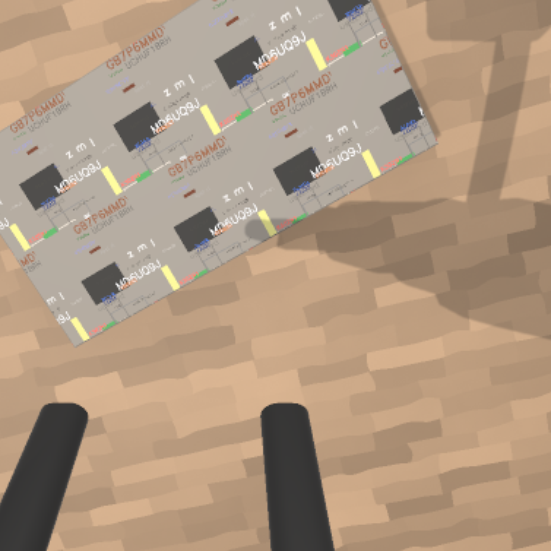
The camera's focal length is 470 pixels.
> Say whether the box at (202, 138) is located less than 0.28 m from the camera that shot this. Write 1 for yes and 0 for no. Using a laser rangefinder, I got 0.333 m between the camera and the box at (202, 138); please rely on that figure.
0
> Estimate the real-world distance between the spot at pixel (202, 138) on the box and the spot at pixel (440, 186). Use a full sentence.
The distance from the spot at pixel (202, 138) on the box to the spot at pixel (440, 186) is 0.186 m.
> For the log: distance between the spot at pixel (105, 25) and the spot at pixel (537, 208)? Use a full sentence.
The distance from the spot at pixel (105, 25) to the spot at pixel (537, 208) is 0.353 m.
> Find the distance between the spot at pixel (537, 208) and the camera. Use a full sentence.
The camera sees the spot at pixel (537, 208) at a depth of 0.39 m.
